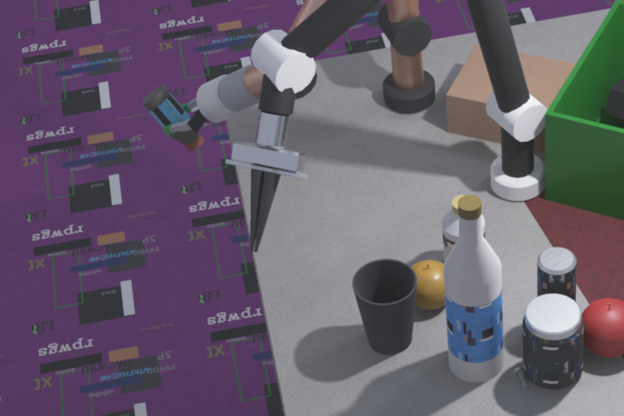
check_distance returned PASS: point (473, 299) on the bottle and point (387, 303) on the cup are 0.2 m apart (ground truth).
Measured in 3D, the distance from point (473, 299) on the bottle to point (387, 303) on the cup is 0.2 m.
